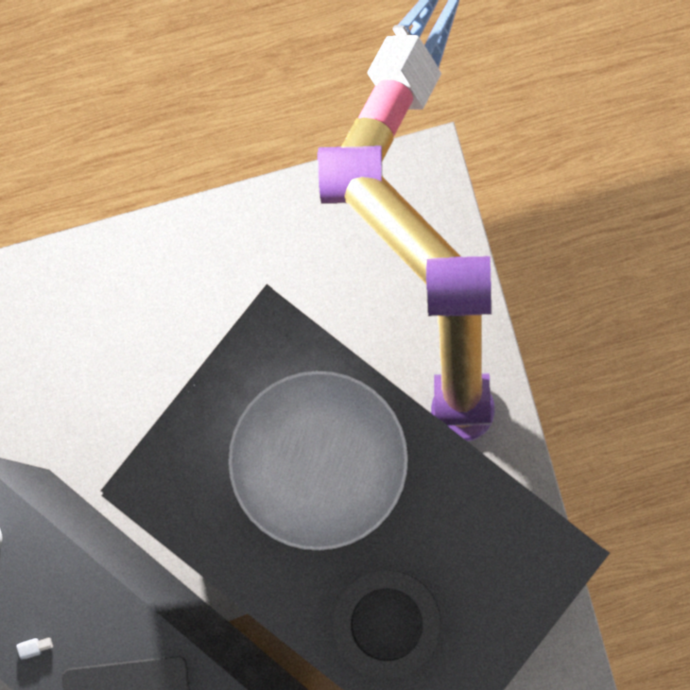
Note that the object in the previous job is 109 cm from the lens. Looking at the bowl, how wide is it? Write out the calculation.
Depth ≈ 215.1 cm
Edge pixels: (229, 460), (406, 460)
Apparent size = 406 − 229 = 177 px
Focal length ≈ 2030 px
Real size = depth × apparent size ÷ focal length = 215.1 × 177 ÷ 2030 = 18.8 cm
